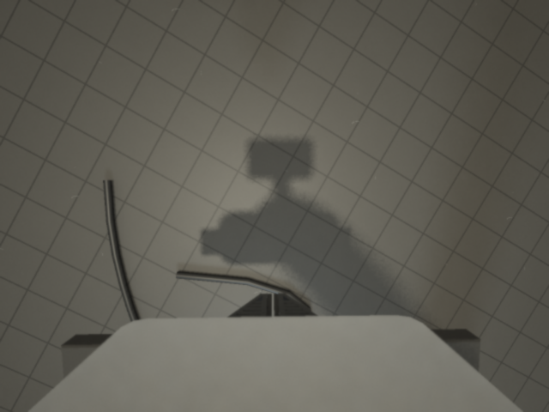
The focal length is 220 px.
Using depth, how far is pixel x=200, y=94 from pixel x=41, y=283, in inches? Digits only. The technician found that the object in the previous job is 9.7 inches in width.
8.5
